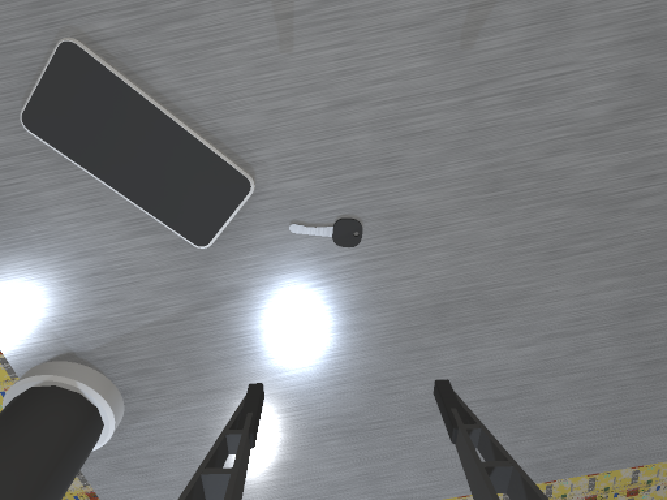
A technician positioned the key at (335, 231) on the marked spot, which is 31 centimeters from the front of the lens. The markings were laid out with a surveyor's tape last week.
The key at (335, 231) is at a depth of 31 centimeters.
